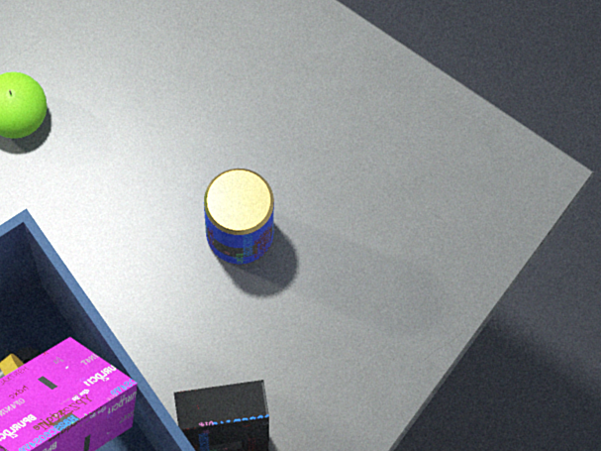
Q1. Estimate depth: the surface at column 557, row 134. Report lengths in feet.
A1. 11.6 ft

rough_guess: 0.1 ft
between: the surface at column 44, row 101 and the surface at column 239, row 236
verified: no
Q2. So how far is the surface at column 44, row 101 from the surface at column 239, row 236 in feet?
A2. 0.9 ft

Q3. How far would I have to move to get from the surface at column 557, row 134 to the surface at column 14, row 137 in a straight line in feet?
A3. 3.8 ft

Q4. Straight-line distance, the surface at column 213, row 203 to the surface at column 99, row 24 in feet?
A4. 1 ft

